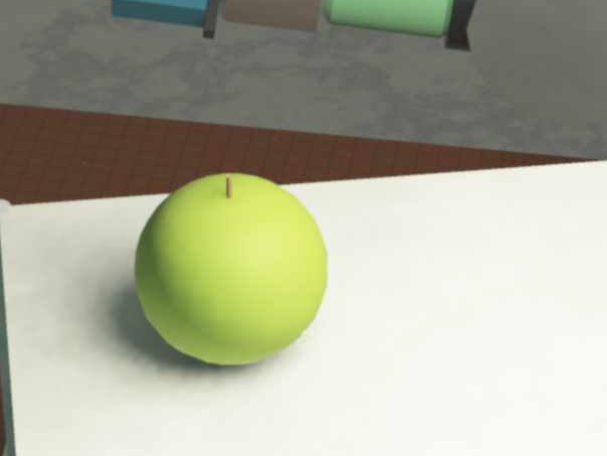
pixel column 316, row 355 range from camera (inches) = 47.1
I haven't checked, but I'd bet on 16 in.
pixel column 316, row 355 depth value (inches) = 47.1
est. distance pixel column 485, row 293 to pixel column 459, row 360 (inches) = 1.8
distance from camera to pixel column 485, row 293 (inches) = 48.3
